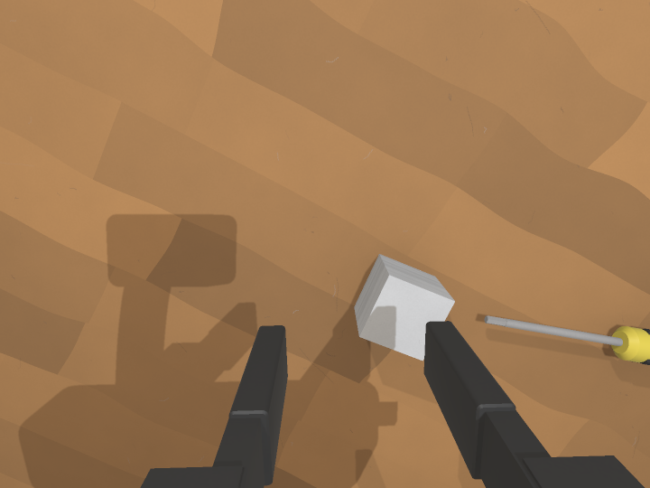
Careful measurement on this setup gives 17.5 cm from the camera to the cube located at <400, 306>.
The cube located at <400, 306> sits 17.5 cm from the camera.
